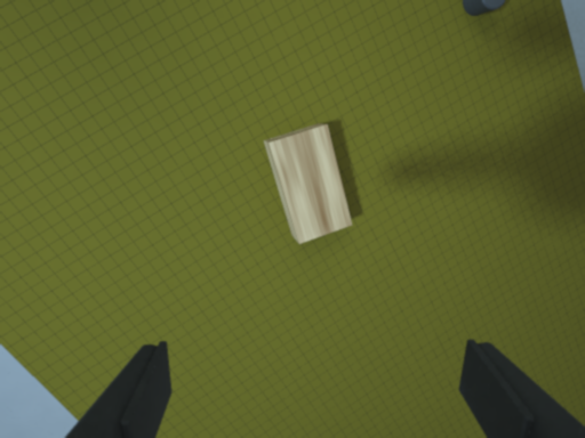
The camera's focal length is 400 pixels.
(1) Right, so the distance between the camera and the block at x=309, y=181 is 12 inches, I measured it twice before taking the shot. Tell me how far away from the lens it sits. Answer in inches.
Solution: 12 inches.
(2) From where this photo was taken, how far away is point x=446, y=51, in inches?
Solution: 13 inches.
